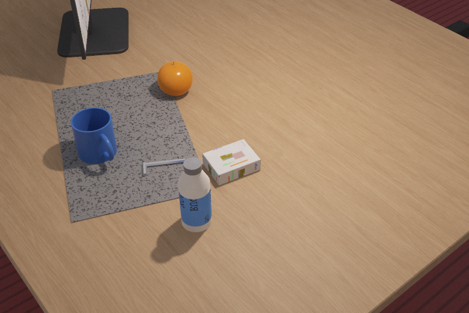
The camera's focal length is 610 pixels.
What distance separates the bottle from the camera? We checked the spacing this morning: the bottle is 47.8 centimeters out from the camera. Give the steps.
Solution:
Distance from the camera = 47.8 cm (from the question)
Answer: 47.8 cm
